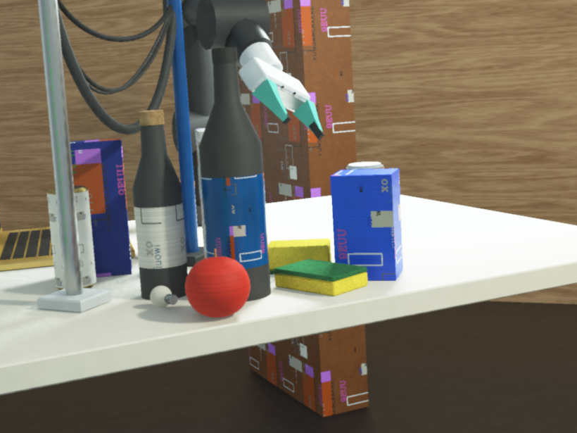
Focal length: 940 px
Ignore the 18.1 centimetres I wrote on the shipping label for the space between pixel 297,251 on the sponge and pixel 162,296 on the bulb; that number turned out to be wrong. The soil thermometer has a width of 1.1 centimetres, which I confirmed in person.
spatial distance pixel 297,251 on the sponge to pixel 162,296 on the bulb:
22.5 centimetres.
